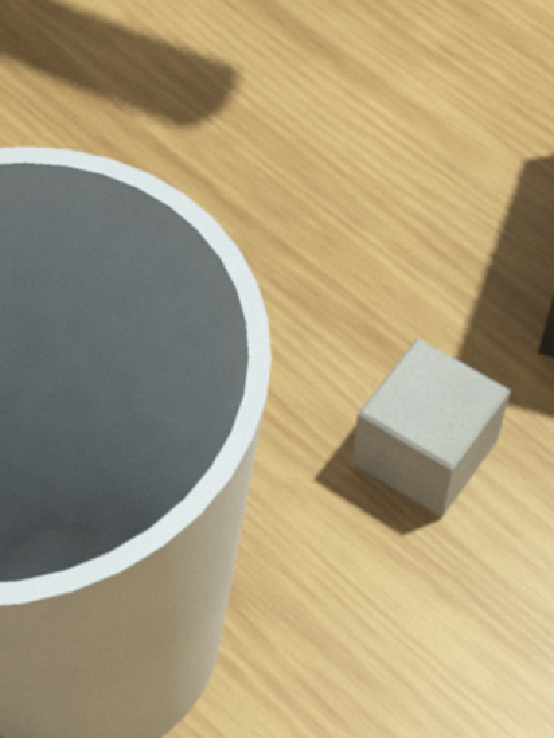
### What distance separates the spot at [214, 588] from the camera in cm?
22.9 cm from the camera.

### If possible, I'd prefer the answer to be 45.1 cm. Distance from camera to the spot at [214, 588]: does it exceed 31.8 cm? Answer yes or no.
no

